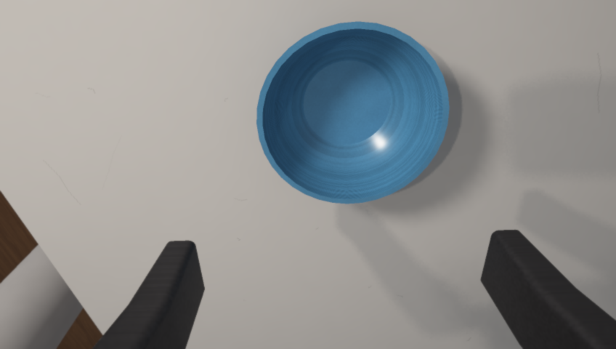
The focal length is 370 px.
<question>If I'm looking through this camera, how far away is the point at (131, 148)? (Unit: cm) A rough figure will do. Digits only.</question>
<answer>23</answer>
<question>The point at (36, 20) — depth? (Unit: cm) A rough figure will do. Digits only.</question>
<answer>20</answer>
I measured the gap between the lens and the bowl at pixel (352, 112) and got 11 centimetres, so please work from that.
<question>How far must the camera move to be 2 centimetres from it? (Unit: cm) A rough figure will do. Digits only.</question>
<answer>9</answer>
